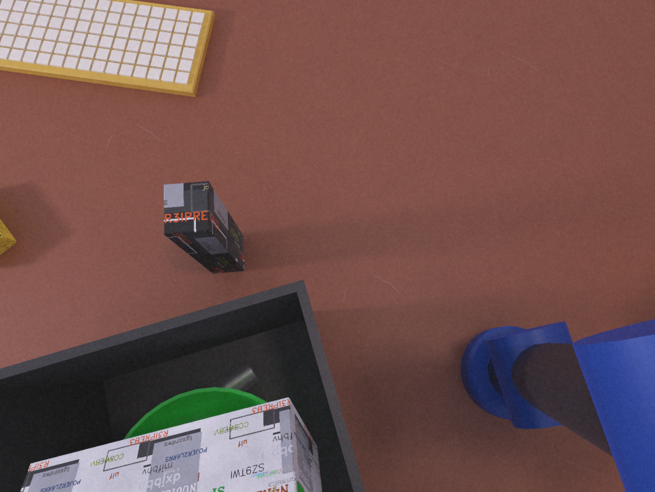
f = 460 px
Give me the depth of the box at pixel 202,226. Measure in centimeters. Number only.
39.8
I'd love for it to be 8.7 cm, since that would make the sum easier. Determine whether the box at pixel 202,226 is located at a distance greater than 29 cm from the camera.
yes
